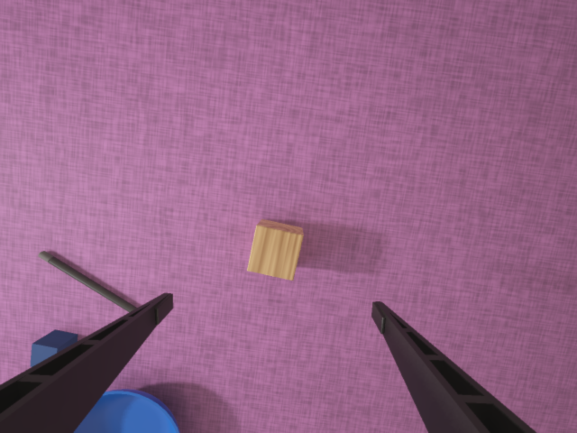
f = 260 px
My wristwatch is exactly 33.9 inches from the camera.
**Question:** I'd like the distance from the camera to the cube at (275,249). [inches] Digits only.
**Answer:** 8.6

